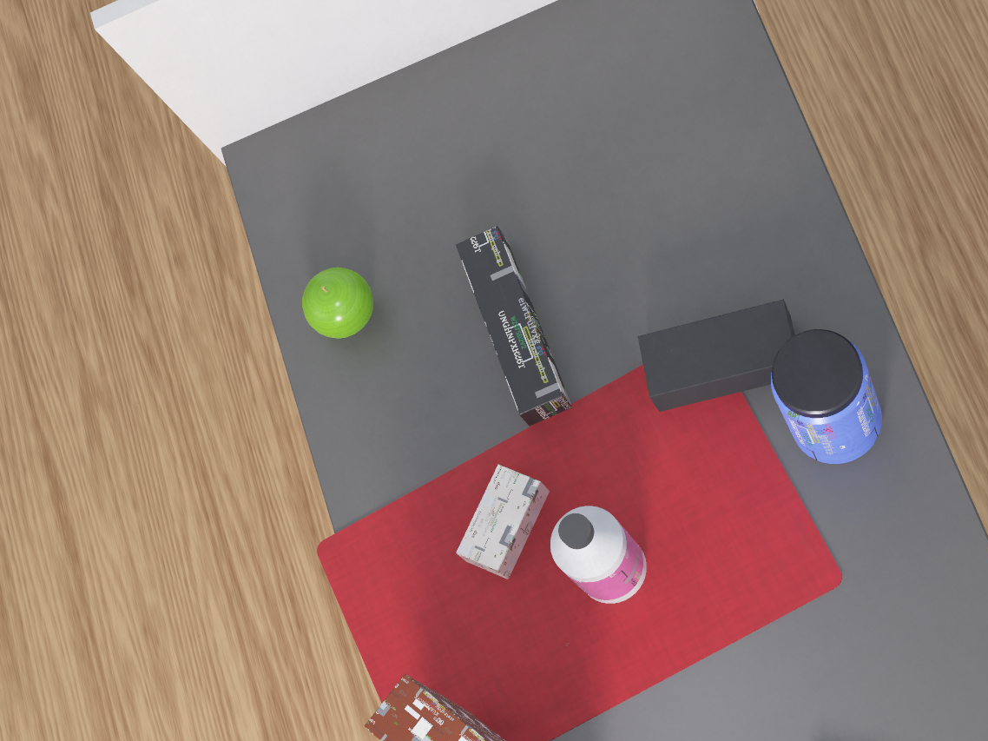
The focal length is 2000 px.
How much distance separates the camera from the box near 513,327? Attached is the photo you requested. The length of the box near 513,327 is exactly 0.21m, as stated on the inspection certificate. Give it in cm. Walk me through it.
True span ≈ 21.0 cm, as given
Edge pixels: (477, 235), (548, 417)
Span in the image = √((548 − 477)² + (417 − 235)²) = 195 px
Depth = focal length × true span / span in the image = 2000 × 21.0 / 195 = 215.4 cm
